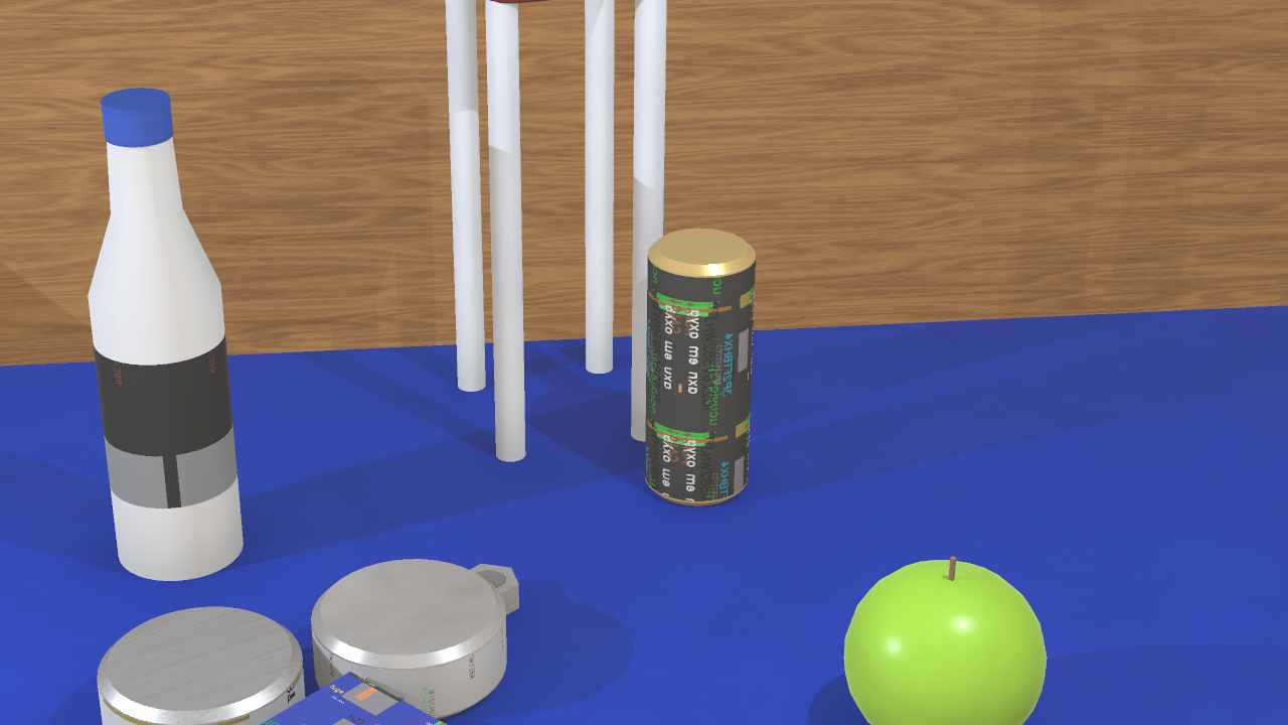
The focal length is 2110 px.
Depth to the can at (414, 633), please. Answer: 908 mm.
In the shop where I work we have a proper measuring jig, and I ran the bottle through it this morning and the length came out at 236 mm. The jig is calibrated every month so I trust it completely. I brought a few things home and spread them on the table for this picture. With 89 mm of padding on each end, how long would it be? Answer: 414 mm.
